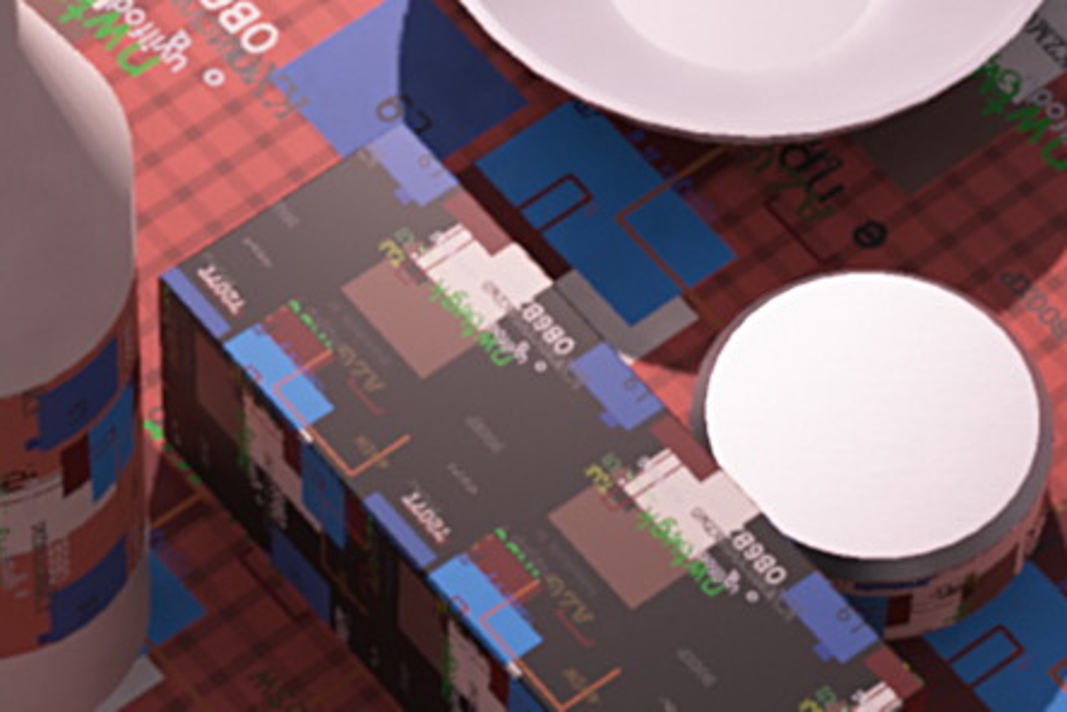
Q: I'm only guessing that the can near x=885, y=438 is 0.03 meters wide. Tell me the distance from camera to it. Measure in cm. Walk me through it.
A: True size ~ 8.7 cm
Opposite edges: (769, 293), (1023, 567)
Size in pixels = sqrt((1023 - 769)**2 + (567 - 293)**2) = 374 px
Focal length ~ 7960 px
Depth = focal length * true size / size in pixels = 7960 * 8.7 / 374 = 185.2 cm
